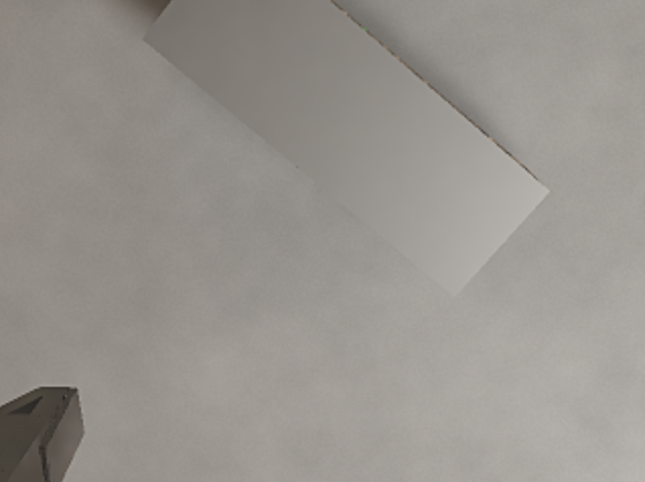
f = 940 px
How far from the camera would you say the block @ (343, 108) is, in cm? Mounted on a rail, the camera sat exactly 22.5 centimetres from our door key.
27.8 centimetres.
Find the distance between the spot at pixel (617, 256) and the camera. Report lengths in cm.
33.7 centimetres.
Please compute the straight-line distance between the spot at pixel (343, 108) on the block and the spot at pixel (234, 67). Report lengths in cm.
3.4 centimetres.
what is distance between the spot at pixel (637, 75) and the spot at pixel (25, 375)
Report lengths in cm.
25.1 centimetres.
